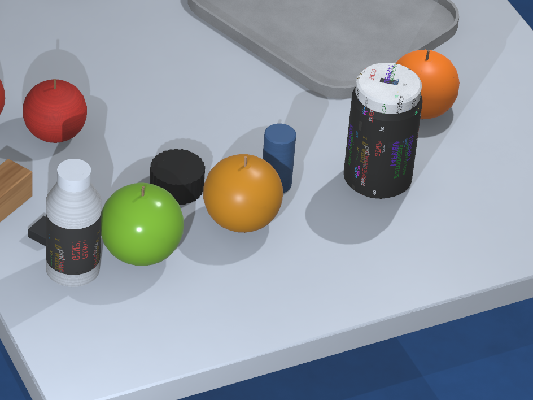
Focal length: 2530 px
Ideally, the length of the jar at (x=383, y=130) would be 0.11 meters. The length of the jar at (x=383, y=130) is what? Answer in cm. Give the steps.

Depth ≈ 237.0 cm
Opposite edges: (374, 198), (391, 63)
Apparent span = √((391 - 374)² + (198 - 63)²) = 136 px
Actual span = depth · apparent span / focal length = 237.0 · 136 / 2530 = 12.7 cm
